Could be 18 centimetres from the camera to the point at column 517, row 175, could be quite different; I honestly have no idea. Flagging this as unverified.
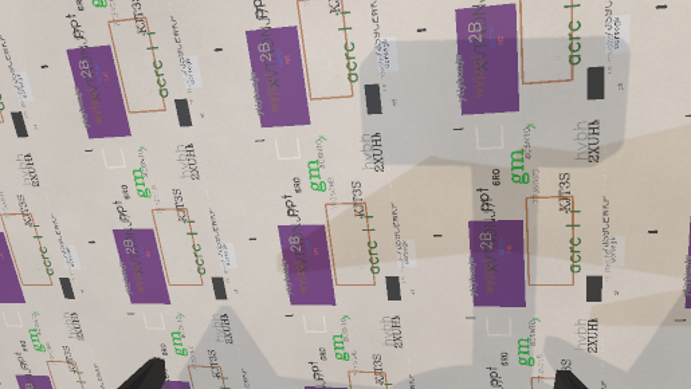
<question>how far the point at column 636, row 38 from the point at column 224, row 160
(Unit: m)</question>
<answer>0.108 metres</answer>
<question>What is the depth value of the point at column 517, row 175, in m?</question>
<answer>0.156 metres</answer>
